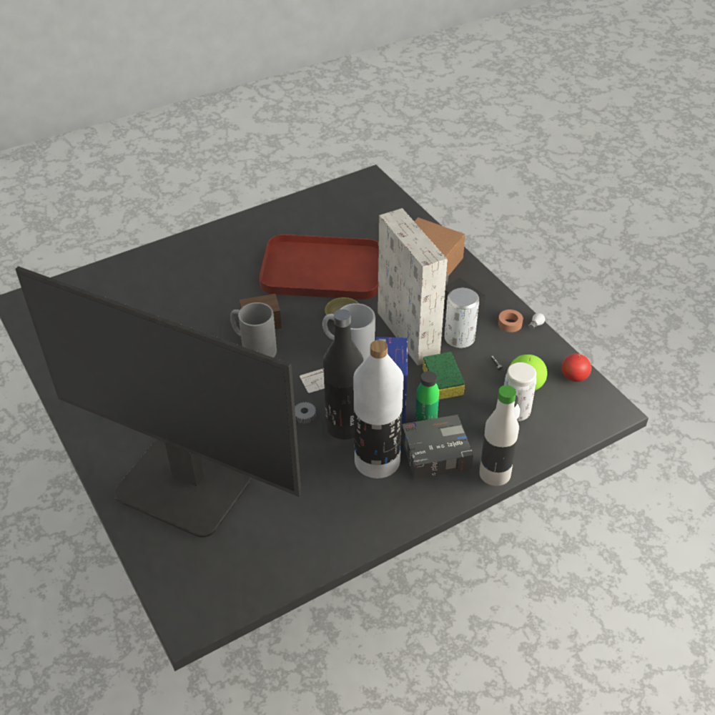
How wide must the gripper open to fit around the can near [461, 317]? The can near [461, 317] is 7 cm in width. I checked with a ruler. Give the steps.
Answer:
Physical span ≈ 7.0 cm, as given
There's nothing to calculate: the width is 7.0 cm.
